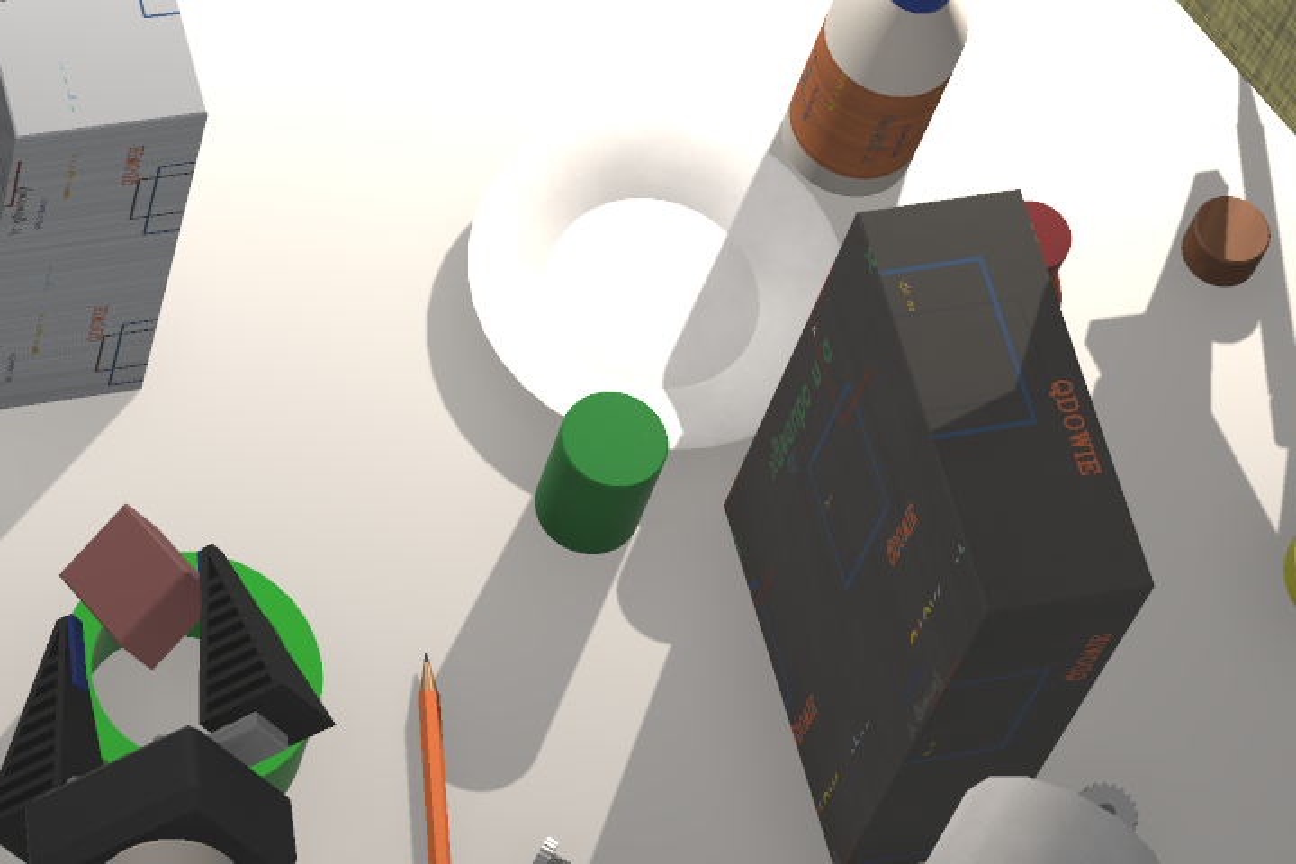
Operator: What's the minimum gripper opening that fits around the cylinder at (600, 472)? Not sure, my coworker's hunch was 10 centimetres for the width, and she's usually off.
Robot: 4 centimetres
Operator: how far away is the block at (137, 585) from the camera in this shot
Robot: 180 centimetres
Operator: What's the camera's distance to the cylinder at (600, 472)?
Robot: 214 centimetres
